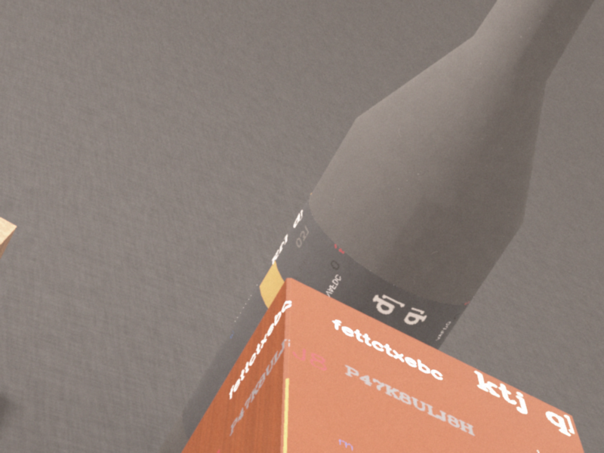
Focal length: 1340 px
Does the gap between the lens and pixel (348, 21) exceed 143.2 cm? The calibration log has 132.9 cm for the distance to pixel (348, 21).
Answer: no
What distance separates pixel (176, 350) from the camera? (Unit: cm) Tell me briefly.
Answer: That's 61.2 cm.
